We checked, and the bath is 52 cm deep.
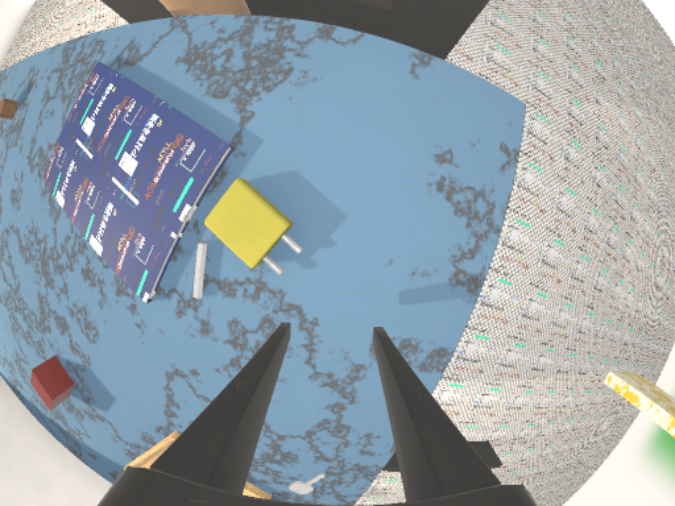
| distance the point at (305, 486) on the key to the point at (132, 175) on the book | 34.8 cm |
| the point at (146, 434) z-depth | 21.1 cm |
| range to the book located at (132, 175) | 15.8 cm |
